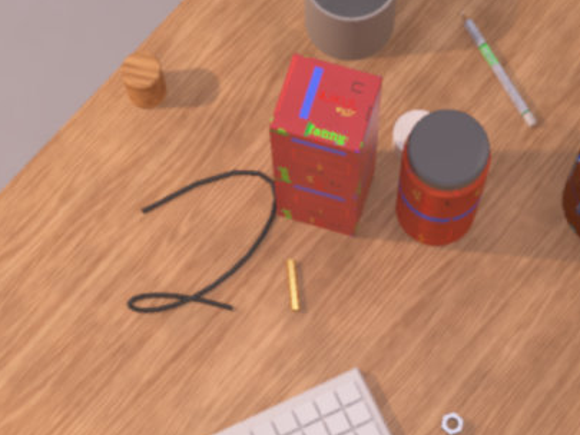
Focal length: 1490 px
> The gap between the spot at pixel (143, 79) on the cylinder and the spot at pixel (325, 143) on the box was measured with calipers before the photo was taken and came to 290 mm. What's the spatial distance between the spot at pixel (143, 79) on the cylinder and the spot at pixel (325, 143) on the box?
290 mm
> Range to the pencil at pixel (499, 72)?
The camera is 1543 mm from the pencil at pixel (499, 72).
